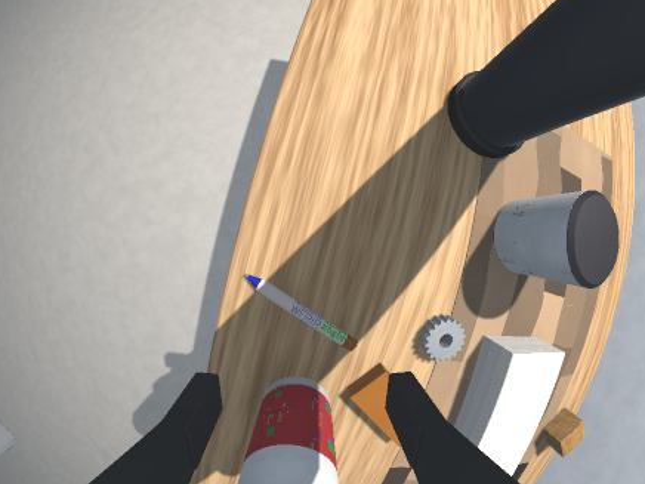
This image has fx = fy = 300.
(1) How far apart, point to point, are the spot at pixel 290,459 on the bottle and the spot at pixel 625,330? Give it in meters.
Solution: 0.785
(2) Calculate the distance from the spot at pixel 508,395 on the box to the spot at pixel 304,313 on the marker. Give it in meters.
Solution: 0.208
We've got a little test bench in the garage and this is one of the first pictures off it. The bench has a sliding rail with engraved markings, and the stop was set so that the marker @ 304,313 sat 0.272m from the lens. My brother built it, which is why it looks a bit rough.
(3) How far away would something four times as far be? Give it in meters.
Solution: 1.088
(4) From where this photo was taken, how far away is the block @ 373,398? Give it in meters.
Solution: 0.265
